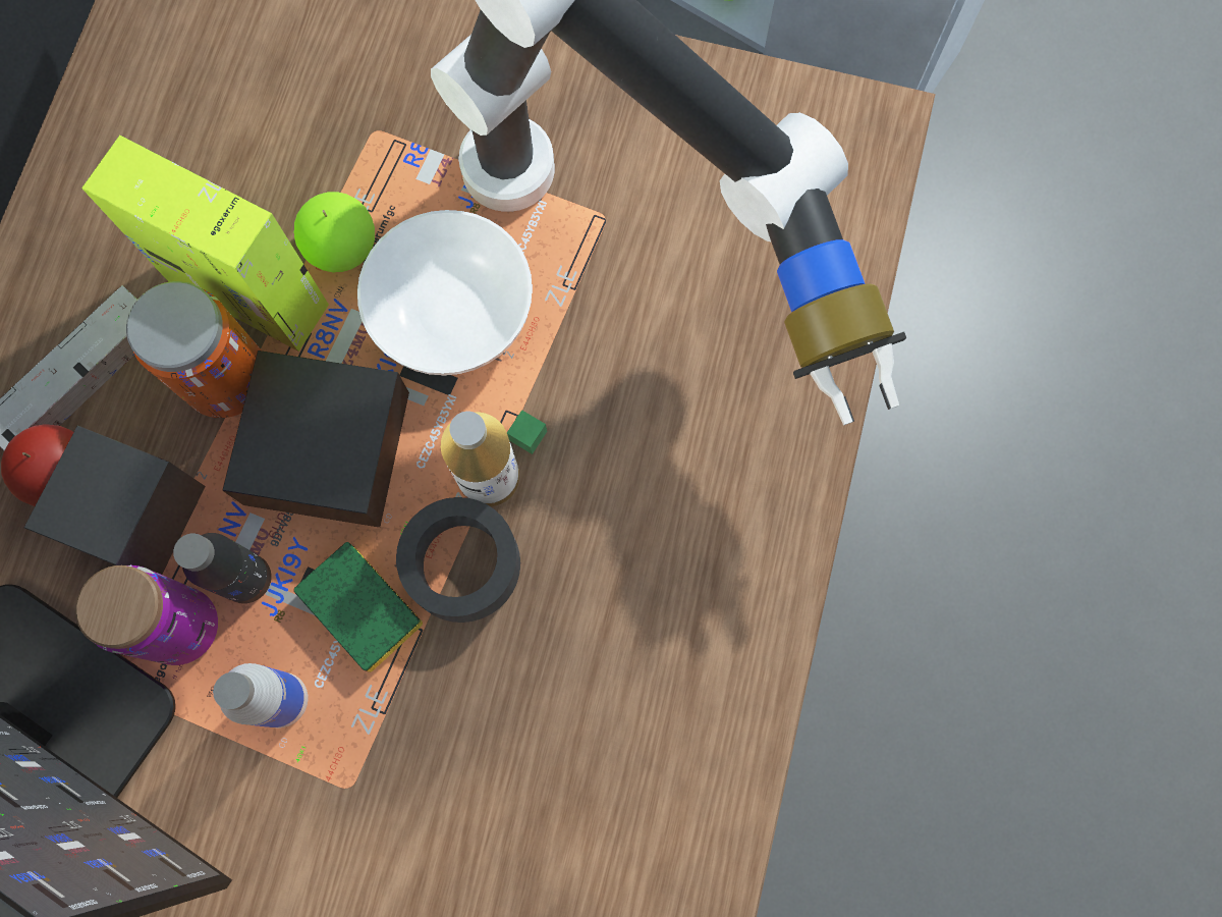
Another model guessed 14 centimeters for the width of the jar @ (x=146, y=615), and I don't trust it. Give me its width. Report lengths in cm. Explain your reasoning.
Distance ≈ 99.4 cm
Opposite edges: (136, 657), (157, 573)
Size in the image = √((157 - 136)² + (657 - 573)²) = 87 px
Focal length ≈ 1180 px
Physical size = distance × size in the image / focal length = 99.4 × 87 / 1180 = 7.3 cm
